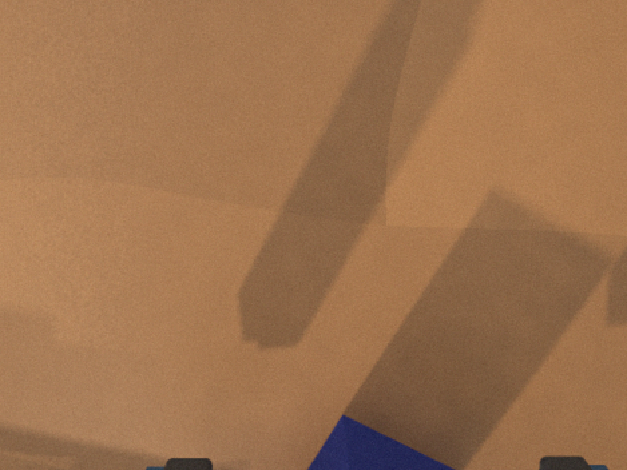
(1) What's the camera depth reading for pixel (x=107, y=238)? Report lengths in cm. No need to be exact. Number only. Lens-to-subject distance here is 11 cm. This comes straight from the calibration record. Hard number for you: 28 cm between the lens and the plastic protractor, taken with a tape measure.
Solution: 11
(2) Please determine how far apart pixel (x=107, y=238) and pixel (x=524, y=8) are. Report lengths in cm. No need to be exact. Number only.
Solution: 8
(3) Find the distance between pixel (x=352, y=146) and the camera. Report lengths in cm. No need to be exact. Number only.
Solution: 11
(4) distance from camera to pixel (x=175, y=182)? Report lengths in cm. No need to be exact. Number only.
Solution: 11
